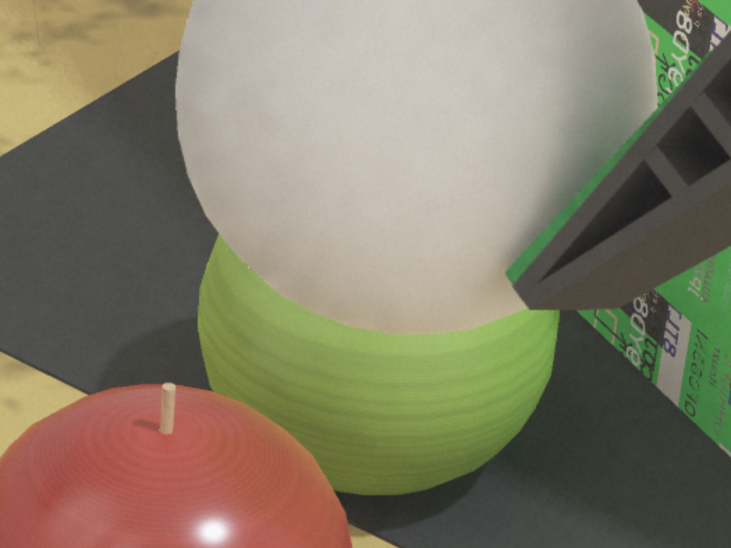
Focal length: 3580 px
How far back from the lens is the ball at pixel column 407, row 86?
38 centimeters

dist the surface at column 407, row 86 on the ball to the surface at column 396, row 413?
37.1 centimeters

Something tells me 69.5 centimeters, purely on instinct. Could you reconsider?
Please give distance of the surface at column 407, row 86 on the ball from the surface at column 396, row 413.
37.1 centimeters

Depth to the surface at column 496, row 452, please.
77.8 centimeters

